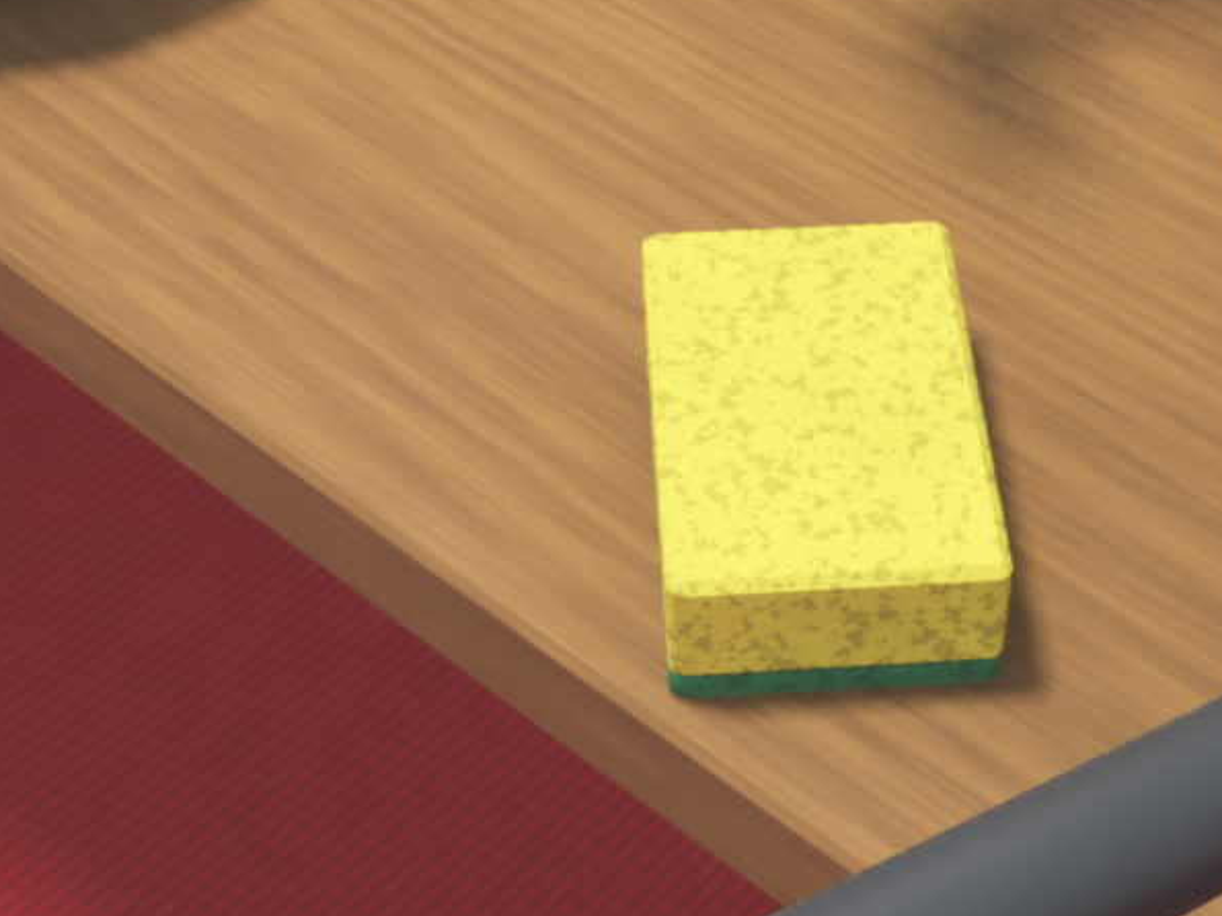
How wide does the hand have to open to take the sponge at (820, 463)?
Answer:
63 mm
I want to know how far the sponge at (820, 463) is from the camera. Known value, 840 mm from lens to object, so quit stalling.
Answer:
840 mm
